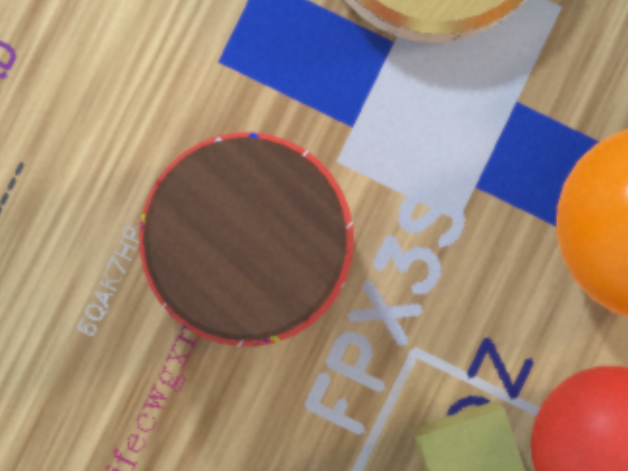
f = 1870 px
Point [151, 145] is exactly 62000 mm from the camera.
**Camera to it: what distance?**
Roughly 683 mm. The 62000 mm figure must have the wrong number or unit.

